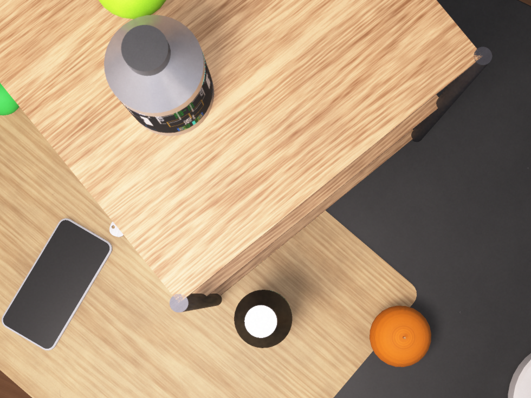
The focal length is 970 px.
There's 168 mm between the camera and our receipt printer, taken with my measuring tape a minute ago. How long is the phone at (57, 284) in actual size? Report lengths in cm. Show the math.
Distance from the camera: about 112.8 cm
Edges: (24, 338), (89, 230)
Span in the image = sqrt((89 - 24)^2 + (338 - 230)^2) = 126 px
Real span = distance from the camera * span in the image / focal length = 112.8 * 126 / 970 = 14.7 cm
